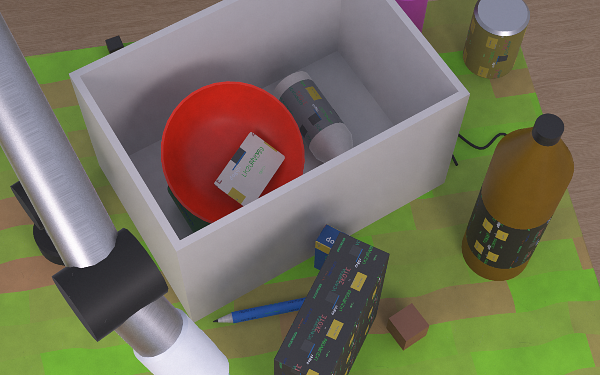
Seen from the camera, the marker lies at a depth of 129 cm.
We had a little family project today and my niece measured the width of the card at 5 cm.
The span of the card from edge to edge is 5 cm.
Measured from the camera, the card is 120 cm away.
